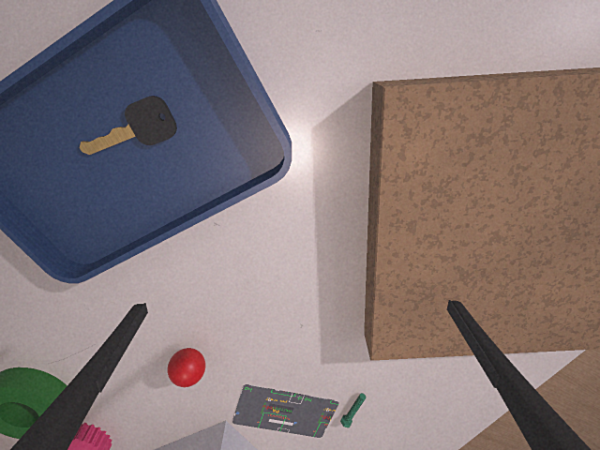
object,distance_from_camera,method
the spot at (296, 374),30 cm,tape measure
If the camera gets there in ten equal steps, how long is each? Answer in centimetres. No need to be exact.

It works out to 3 cm.

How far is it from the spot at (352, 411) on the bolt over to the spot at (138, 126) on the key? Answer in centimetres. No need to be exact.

Between the spot at (352, 411) on the bolt and the spot at (138, 126) on the key, the distance is 28 cm.

